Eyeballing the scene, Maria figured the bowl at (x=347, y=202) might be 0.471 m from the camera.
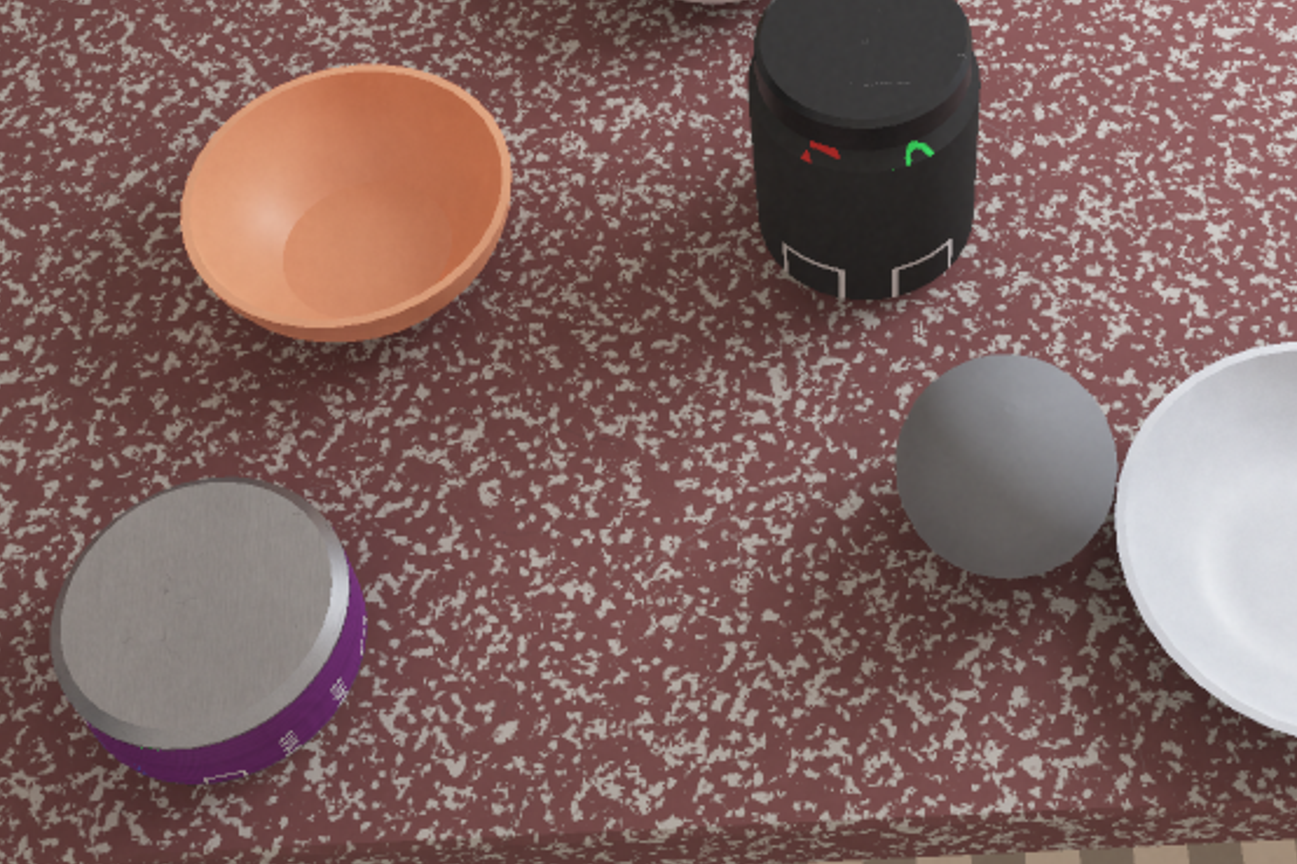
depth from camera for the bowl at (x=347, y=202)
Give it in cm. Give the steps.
Physical span ~ 10.6 cm
Opposite edges: (183, 203), (509, 203)
Span in pixels = 509 - 183 = 326 px
Focal length ~ 2090 px
Depth = focal length * physical span / span in pixels = 2090 * 10.6 / 326 = 68.0 cm
